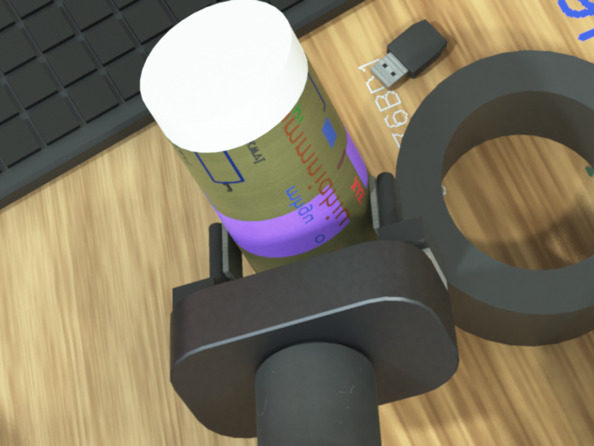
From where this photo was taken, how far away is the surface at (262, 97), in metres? 0.58
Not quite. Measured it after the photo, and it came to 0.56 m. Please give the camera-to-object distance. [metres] 0.56
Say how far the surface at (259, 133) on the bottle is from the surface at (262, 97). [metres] 0.014
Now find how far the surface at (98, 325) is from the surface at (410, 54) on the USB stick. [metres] 0.172
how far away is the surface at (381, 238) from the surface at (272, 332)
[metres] 0.053
